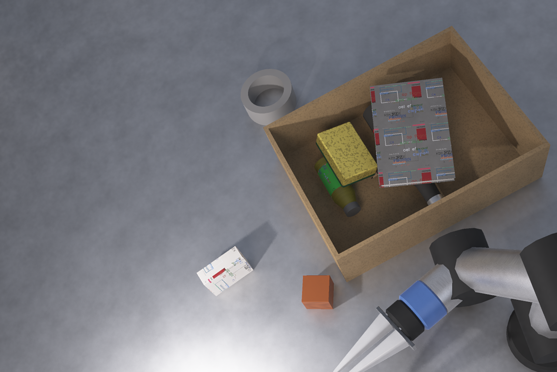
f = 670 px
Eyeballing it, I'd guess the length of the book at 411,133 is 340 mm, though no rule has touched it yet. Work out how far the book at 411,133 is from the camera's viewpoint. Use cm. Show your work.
Physical size ≈ 19.3 cm
Edge pixels: (405, 82), (417, 184)
Size in pixels = √((417 - 405)² + (184 - 82)²) = 103 px
Depth = focal length × physical size / size in pixels = 670 × 19.3 / 103 = 125.5 cm
